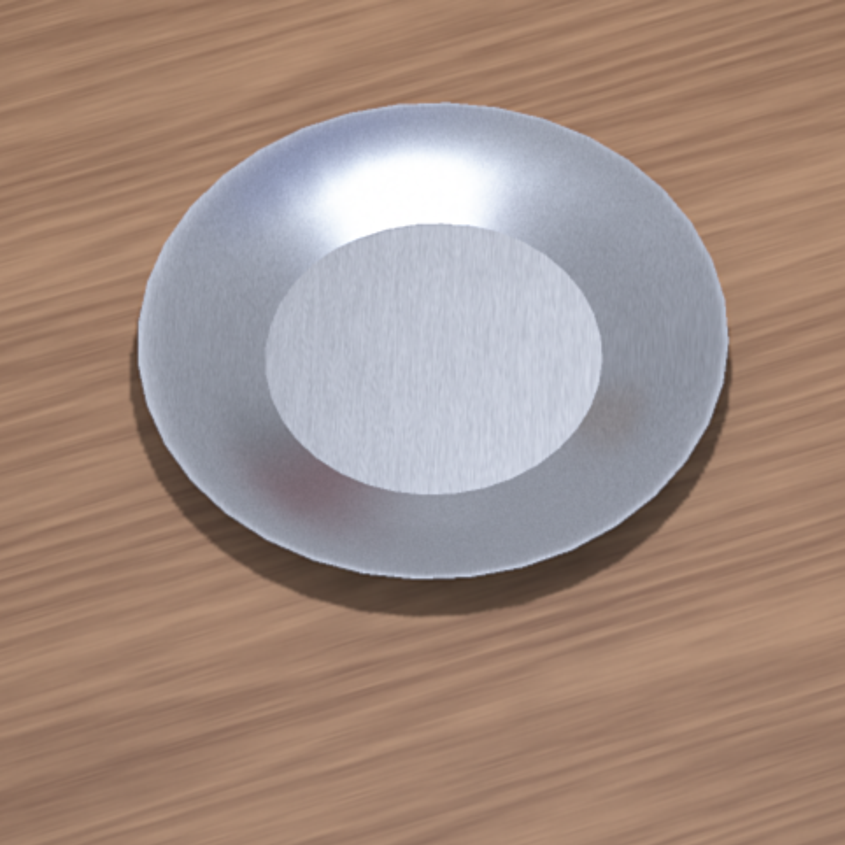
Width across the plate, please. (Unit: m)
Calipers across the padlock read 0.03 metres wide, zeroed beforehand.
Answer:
0.25 m.
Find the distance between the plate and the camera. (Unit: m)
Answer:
1.75 m.
